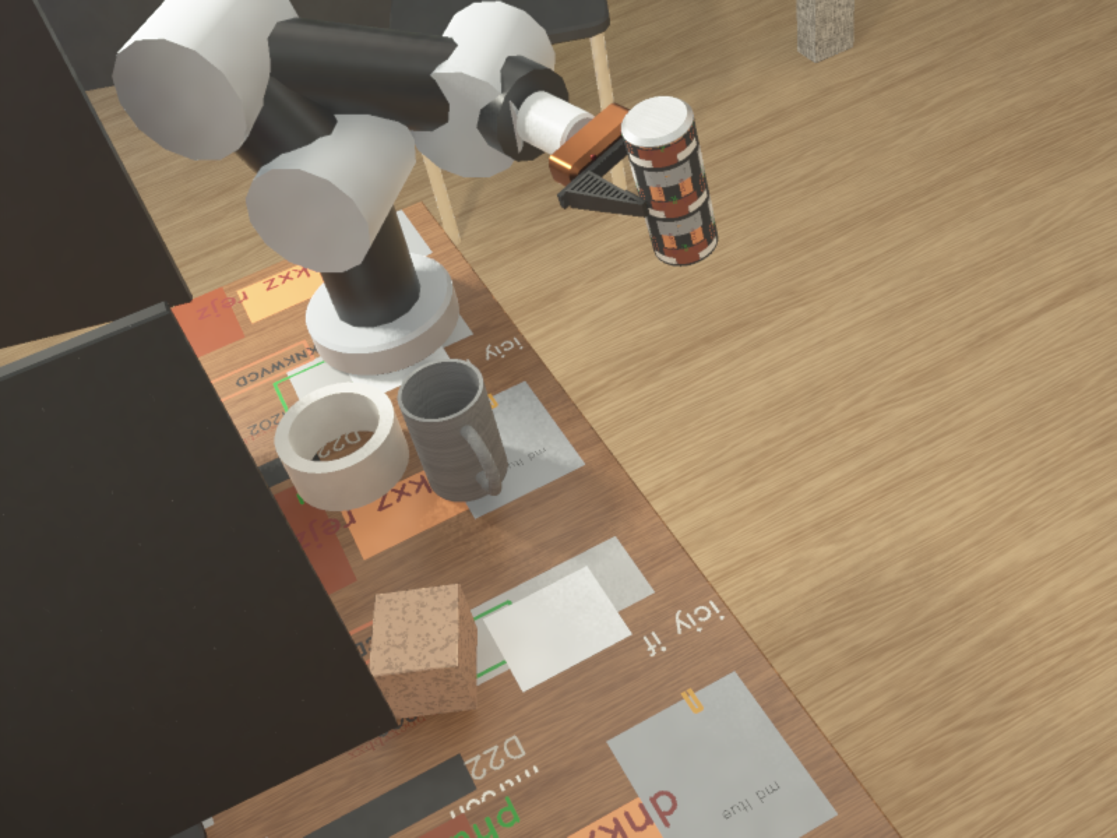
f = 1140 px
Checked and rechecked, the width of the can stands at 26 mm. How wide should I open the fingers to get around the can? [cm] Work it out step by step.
True size ≈ 2.6 cm (from the question)
Answer: 2.6 cm
